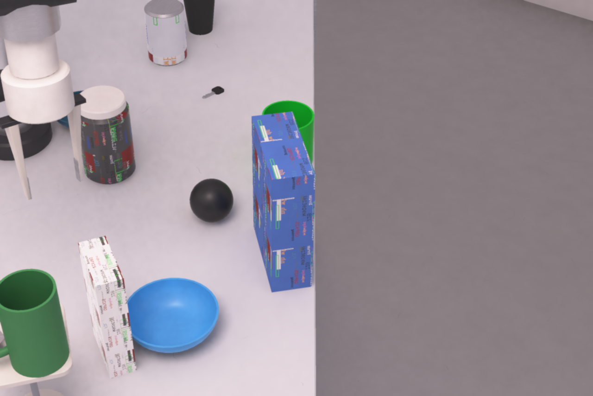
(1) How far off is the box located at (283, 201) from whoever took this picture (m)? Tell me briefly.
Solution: Roughly 1.3m from the viewpoint.
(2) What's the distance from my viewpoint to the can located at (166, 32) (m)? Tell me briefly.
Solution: The can located at (166, 32) sits about 1.8m away.
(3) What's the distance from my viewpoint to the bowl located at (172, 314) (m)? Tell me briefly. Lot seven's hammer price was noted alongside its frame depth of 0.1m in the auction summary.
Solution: The camera is 1.3m from the bowl located at (172, 314).
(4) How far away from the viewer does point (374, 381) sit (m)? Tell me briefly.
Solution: I'd say 2.3m.
